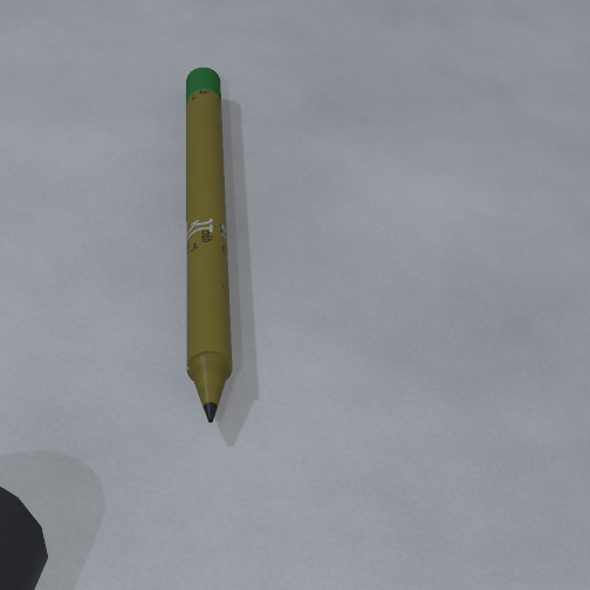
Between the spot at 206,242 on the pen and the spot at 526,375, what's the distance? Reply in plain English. Measured point to point, the spot at 206,242 on the pen and the spot at 526,375 are 7 centimeters apart.
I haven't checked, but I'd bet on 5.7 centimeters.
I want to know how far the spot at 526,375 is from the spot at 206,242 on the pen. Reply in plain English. The vector from the spot at 206,242 on the pen to the spot at 526,375 has a length of 7 centimeters.
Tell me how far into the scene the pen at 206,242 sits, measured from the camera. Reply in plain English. The range from the camera to the pen at 206,242 is 29.6 centimeters.
